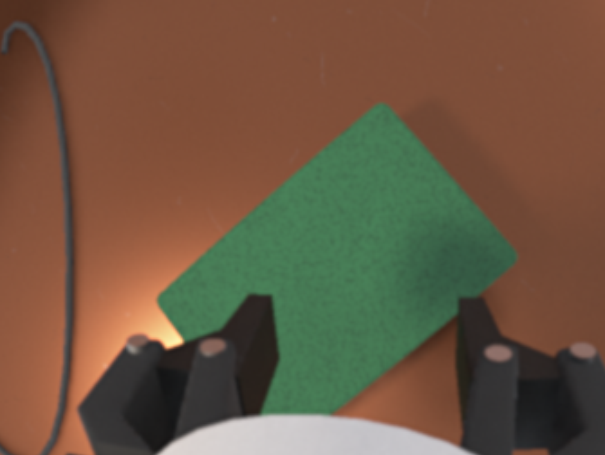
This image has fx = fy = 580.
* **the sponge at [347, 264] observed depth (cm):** 18.7
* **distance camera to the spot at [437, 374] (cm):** 20.8
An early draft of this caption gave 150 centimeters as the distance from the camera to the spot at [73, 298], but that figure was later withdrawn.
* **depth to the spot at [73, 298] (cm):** 24.9
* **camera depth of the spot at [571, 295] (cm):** 19.7
